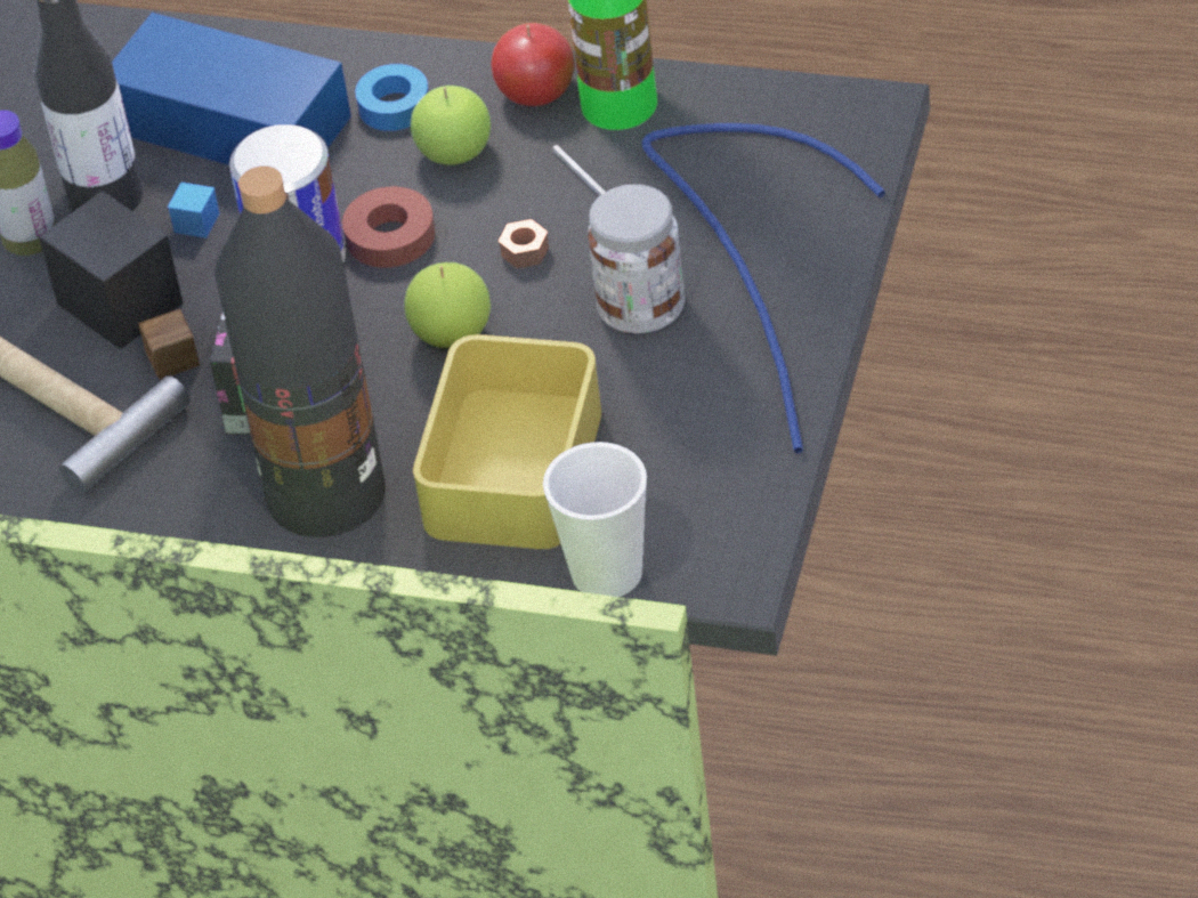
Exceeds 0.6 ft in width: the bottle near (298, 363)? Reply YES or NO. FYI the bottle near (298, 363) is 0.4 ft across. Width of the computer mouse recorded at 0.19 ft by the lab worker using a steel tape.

NO.

